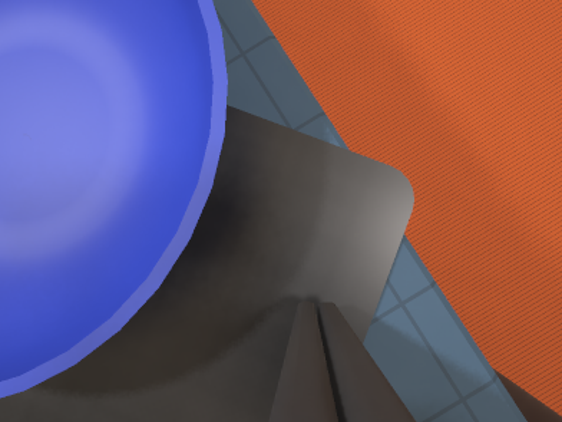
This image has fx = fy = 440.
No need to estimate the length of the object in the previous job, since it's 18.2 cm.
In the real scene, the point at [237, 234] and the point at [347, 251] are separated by 3 cm, point to point.
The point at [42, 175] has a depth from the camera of 12.1 cm.
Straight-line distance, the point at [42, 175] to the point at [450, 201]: 102.2 cm.
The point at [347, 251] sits 12.1 cm from the camera.
